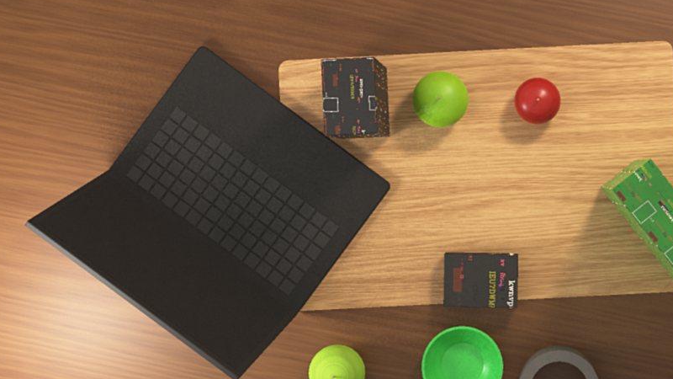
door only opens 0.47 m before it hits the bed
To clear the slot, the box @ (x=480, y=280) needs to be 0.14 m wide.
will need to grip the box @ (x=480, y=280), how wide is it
Probably around 0.09 m.
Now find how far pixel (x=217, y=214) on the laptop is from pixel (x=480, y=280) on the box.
My estimate is 0.35 m.
